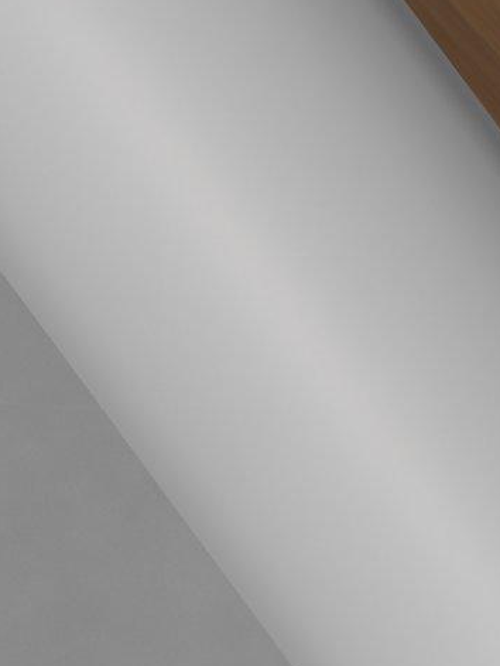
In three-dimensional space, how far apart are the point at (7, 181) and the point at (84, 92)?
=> 1.4 centimetres
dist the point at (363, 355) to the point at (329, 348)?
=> 0.4 centimetres
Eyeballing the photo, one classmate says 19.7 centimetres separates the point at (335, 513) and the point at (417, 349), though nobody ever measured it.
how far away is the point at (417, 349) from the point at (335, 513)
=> 1.9 centimetres
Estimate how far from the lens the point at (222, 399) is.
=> 24.2 centimetres
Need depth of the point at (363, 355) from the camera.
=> 23.7 centimetres
